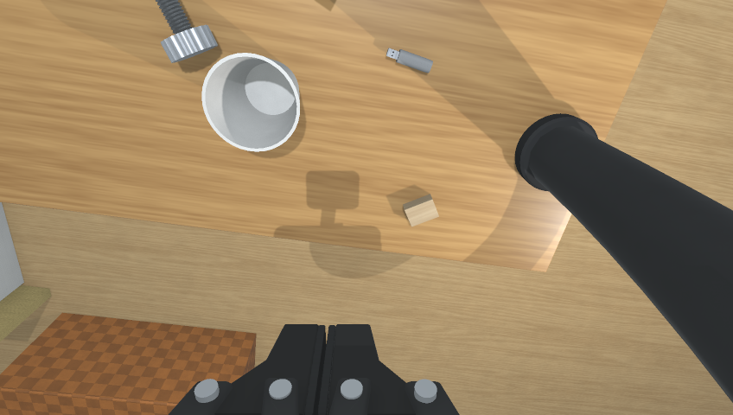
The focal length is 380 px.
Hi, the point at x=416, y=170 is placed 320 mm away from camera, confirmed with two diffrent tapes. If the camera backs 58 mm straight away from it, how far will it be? 378 mm
